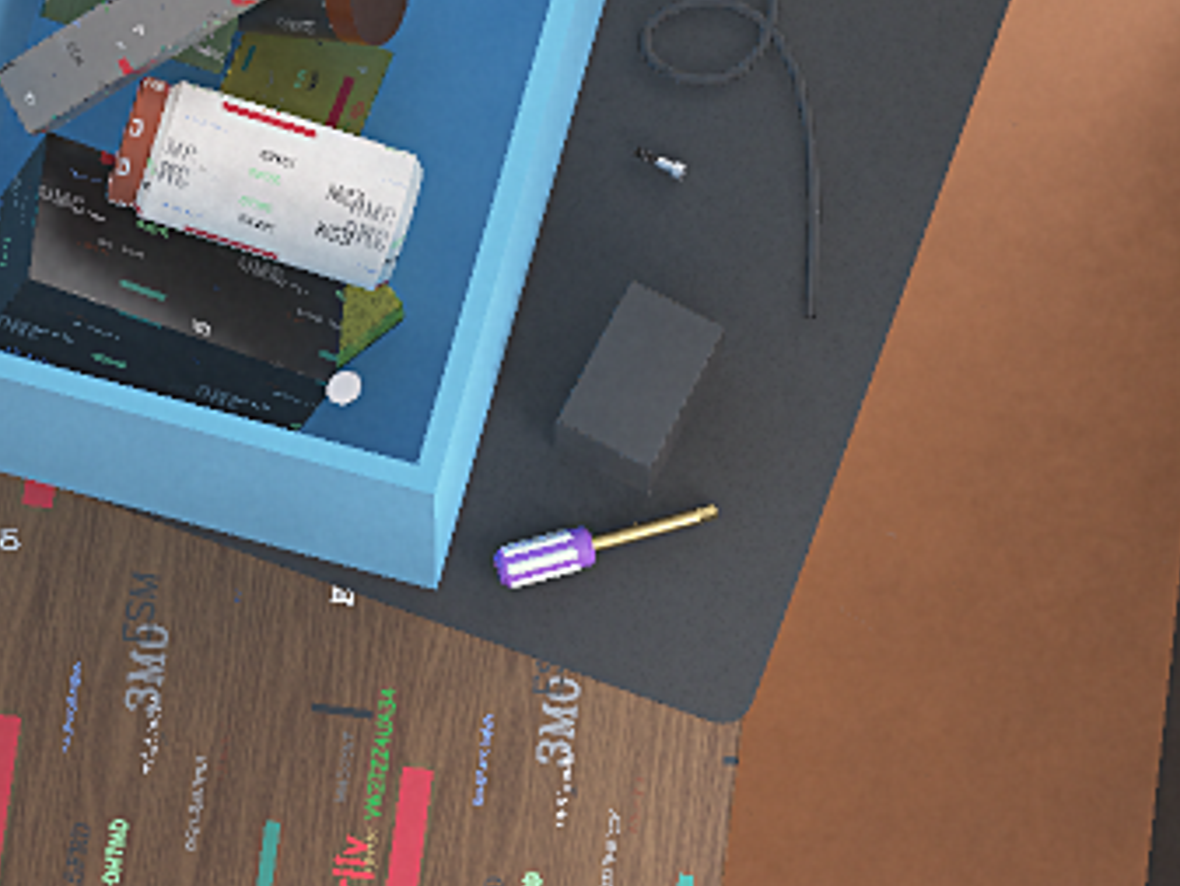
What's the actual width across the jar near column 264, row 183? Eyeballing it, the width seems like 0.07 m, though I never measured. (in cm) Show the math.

Depth: about 399.8 cm
Endpoints: (244, 246), (286, 113)
Size in pixels = sqrt((286 - 244)^2 + (246 - 113)^2) = 139 px
Focal length: about 7940 px
Physical size = depth * size in pixels / focal length = 399.8 * 139 / 7940 = 7.0 cm
